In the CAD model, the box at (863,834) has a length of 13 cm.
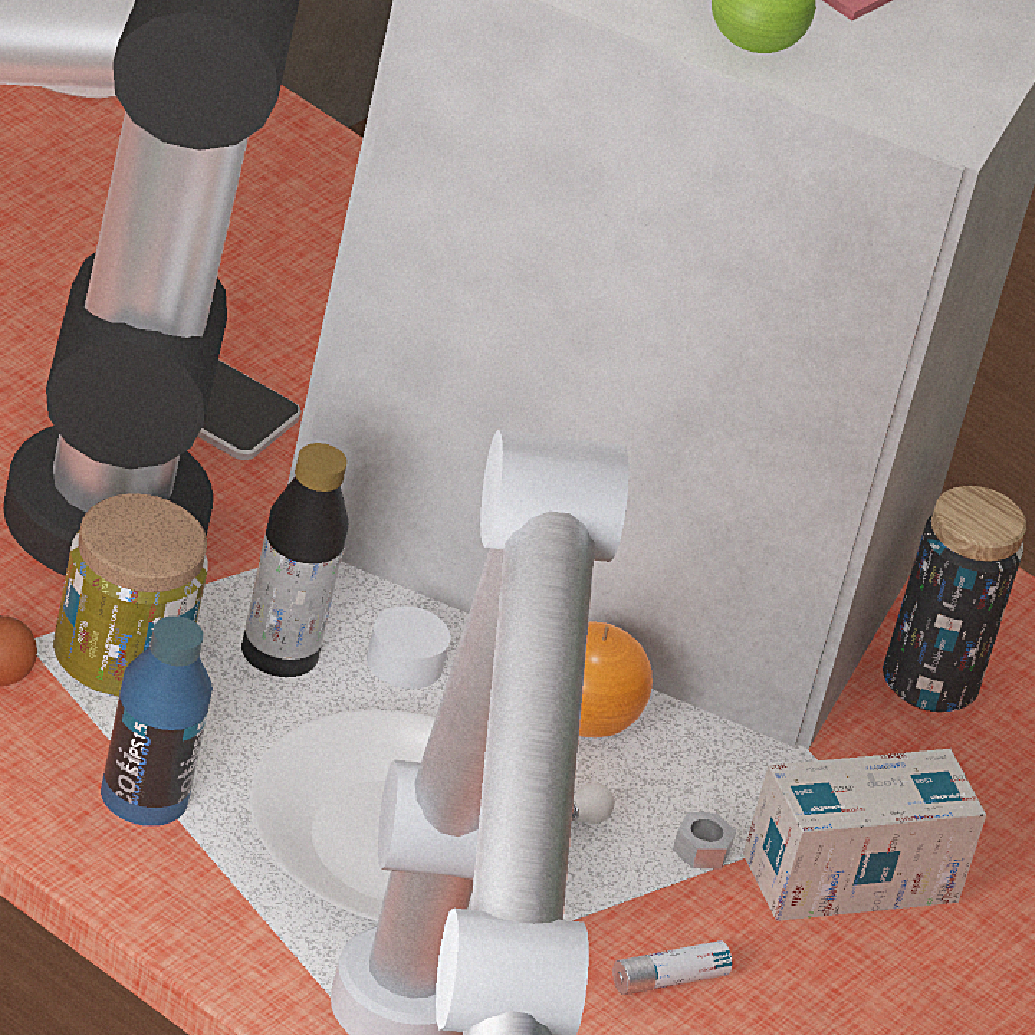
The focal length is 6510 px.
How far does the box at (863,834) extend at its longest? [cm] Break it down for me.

Physical size ≈ 13.0 cm (as stated)
So the length is 13.0 cm.
